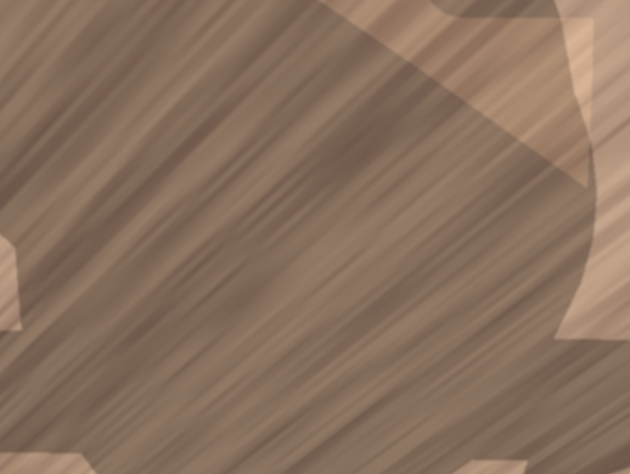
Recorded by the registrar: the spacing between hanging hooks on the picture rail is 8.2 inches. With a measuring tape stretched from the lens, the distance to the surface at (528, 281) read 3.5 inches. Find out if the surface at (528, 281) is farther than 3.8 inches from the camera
no
